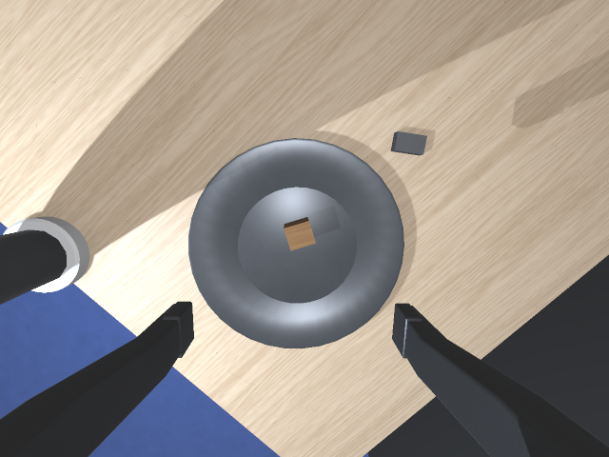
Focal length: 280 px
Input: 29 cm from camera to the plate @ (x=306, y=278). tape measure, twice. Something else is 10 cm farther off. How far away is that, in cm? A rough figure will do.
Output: It works out to 39 cm.
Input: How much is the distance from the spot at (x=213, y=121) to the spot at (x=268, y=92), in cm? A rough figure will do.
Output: I get 6 cm.
